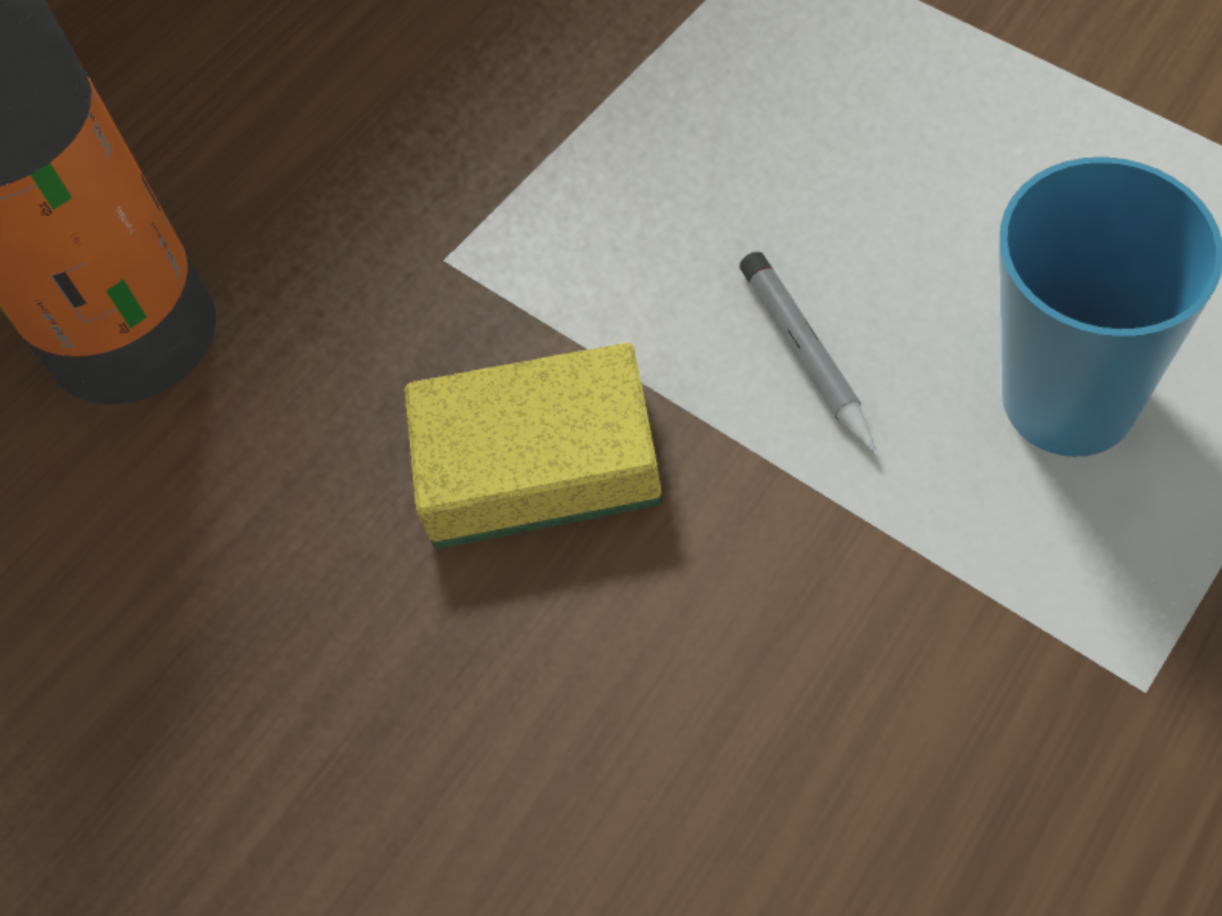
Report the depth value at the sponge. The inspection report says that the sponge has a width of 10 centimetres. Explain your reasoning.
Physical span ≈ 10.0 cm, as given
Endpoints: (412, 467), (648, 424)
Span in the image = √((648 - 412)² + (467 - 424)²) = 240 px
Focal length ≈ 1570 px
Depth = focal length × physical span / span in the image = 1570 × 10.0 / 240 = 65.4 cm
